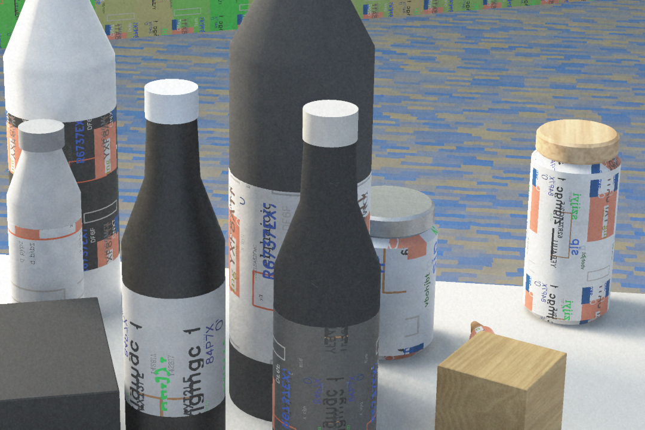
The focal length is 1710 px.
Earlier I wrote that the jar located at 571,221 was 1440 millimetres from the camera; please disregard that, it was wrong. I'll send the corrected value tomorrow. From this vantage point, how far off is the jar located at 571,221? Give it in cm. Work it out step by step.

Actual size ≈ 6.0 cm
Opposite edges: (527, 219), (615, 224)
Size in pixels = √((615 - 527)² + (224 - 219)²) = 88 px
Distance = focal length × actual size / size in pixels = 1710 × 6.0 / 88 = 116.6 cm
